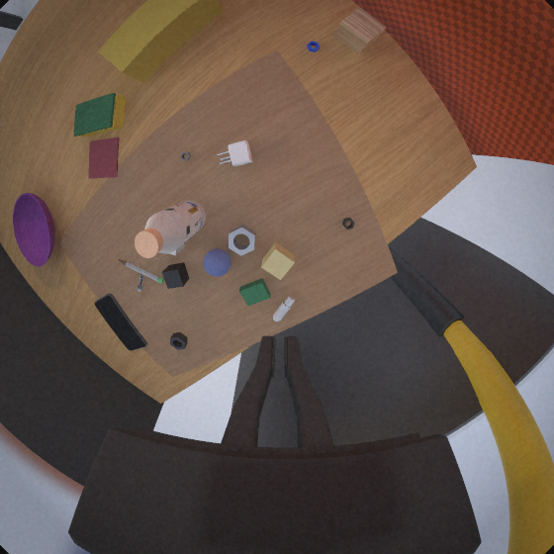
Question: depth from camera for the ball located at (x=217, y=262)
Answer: Its depth is about 0.34 m.

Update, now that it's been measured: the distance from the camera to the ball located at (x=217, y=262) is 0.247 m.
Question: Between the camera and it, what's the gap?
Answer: 0.247 m, as you mentioned.

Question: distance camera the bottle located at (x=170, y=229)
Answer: The camera is 0.179 m from the bottle located at (x=170, y=229).

